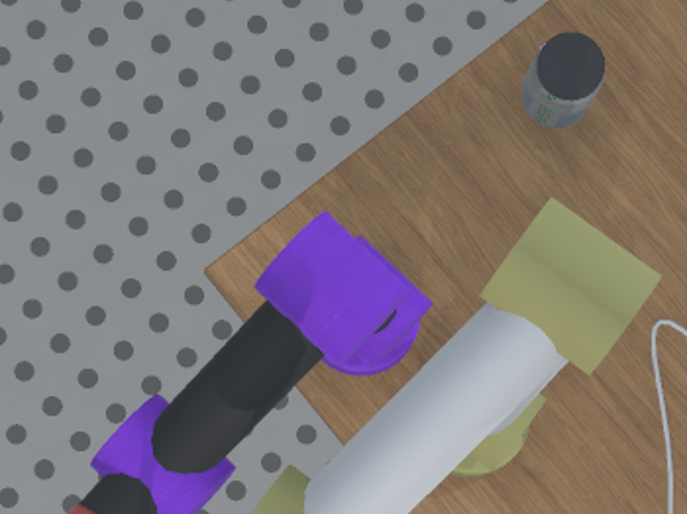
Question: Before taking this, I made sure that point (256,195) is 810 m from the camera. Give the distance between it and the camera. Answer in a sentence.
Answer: About 3.36 m, going by the photo. Is 810 m a typo?

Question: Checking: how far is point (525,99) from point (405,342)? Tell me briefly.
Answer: Roughly 0.26 m in a straight line.

